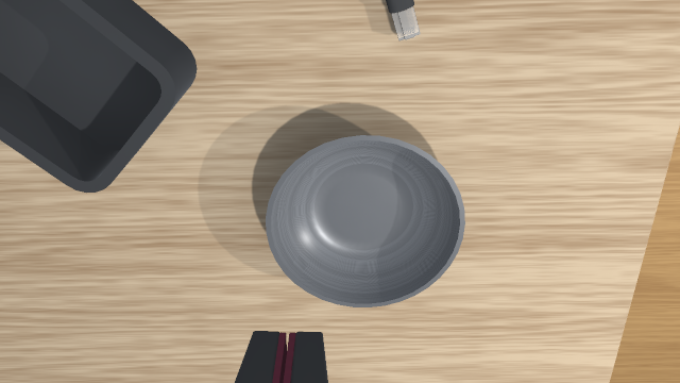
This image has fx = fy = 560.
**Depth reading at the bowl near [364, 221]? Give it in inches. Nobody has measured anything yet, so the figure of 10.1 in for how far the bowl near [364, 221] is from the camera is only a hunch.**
13.9 in

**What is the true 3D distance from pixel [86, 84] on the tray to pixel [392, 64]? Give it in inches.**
6.8 in

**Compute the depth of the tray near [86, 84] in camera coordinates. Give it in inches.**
12.4 in

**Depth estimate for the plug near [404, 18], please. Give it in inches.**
11.4 in

